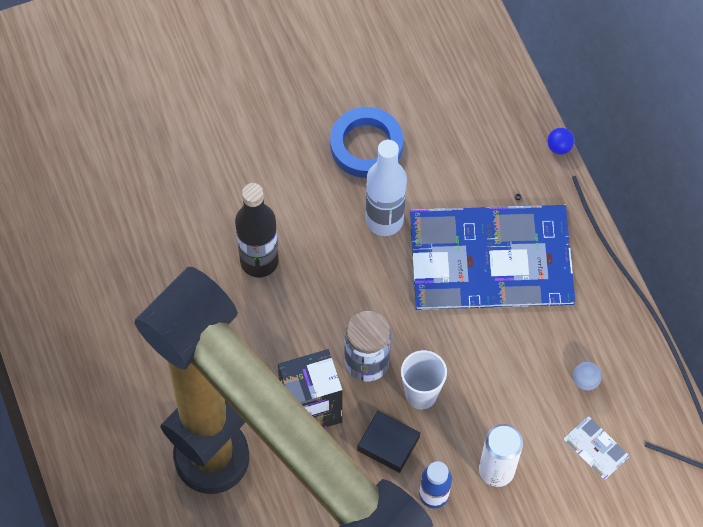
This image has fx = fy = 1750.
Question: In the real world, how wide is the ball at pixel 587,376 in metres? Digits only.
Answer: 0.04

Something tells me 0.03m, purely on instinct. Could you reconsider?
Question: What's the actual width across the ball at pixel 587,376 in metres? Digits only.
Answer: 0.04

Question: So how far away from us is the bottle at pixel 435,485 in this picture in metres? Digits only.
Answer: 2.47

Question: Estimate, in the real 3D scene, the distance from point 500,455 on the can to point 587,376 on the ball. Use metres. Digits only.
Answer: 0.23

